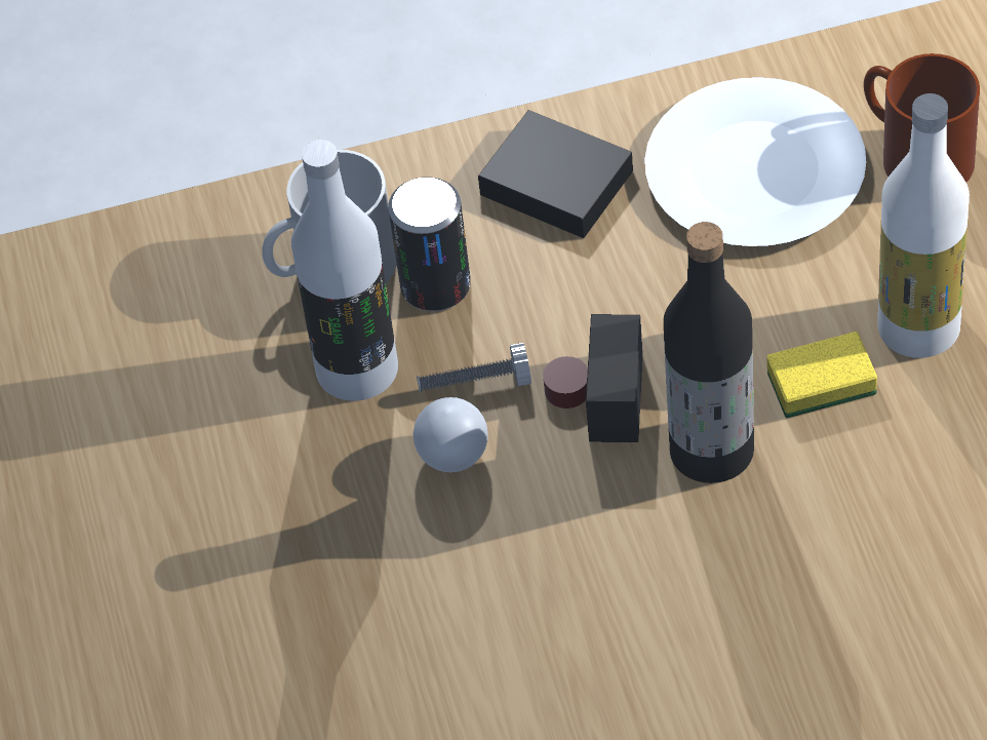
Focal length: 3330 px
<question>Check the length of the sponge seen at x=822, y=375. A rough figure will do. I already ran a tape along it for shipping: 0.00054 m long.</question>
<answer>About 0.1 m, going by the photo. Is 0.00054 m a typo?</answer>
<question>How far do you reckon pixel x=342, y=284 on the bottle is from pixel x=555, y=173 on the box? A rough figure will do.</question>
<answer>Around 0.3 m, point to point.</answer>
